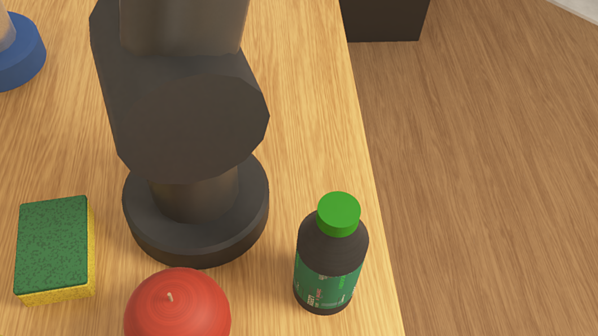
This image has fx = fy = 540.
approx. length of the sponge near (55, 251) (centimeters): 9.1
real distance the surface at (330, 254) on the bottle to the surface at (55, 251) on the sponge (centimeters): 23.4
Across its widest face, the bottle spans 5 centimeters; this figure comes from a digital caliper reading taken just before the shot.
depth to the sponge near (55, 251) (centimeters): 44.9
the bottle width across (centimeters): 5
